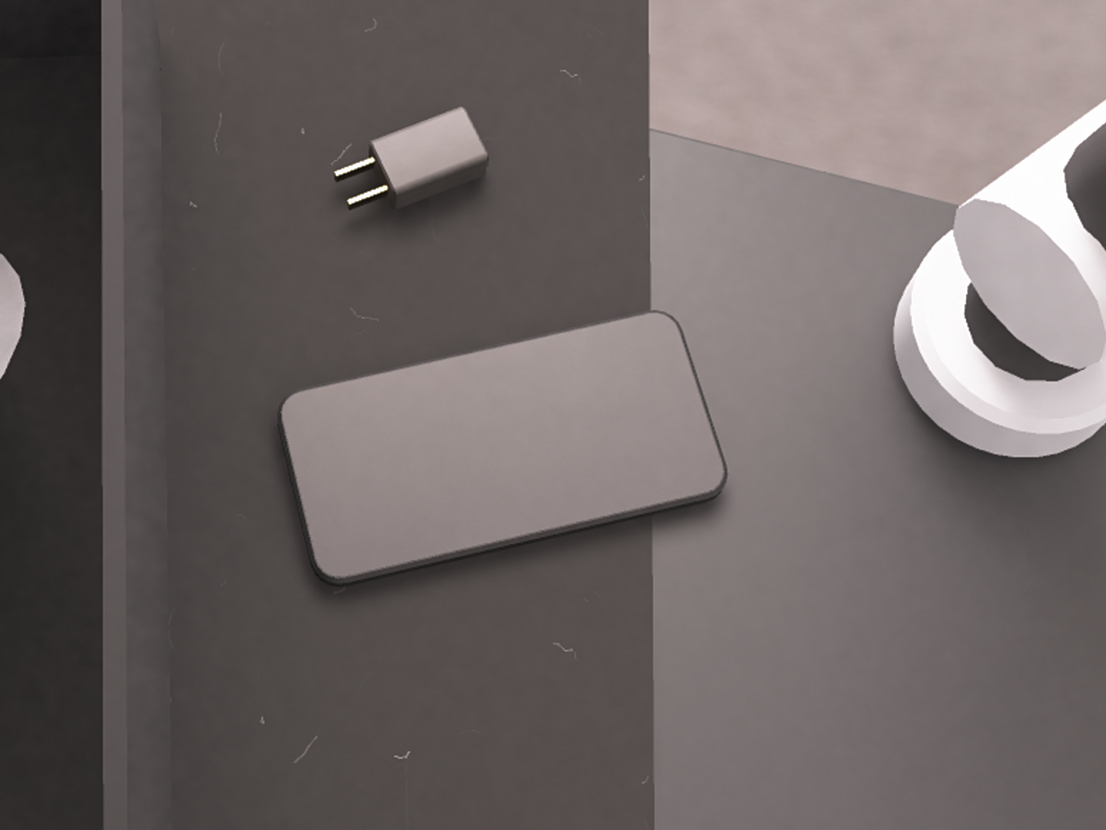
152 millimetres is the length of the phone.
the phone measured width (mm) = 73
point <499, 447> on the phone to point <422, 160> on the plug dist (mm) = 114
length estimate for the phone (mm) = 152
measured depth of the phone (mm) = 778
